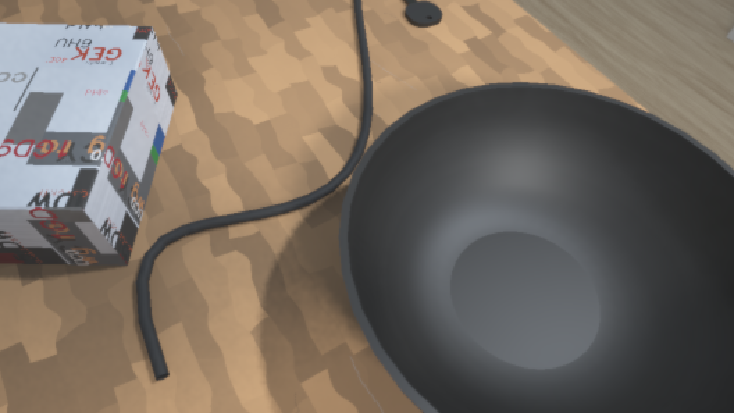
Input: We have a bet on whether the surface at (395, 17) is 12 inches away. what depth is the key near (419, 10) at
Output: The key near (419, 10) has a depth from the camera of 12.6 inches.
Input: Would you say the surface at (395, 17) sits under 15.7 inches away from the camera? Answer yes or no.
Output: Yes
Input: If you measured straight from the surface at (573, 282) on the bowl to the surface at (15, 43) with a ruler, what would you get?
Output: The Euclidean distance from the surface at (573, 282) on the bowl to the surface at (15, 43) measures 10.9 inches.
